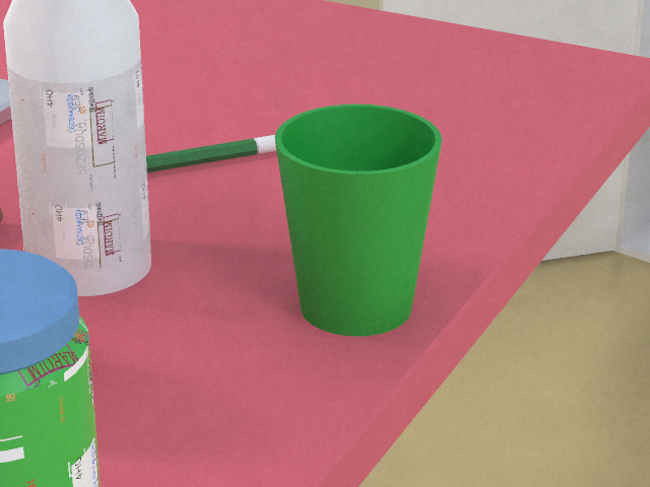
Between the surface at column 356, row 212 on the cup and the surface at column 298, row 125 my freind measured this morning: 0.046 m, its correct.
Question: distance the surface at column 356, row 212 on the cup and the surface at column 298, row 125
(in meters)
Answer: 0.046 m.

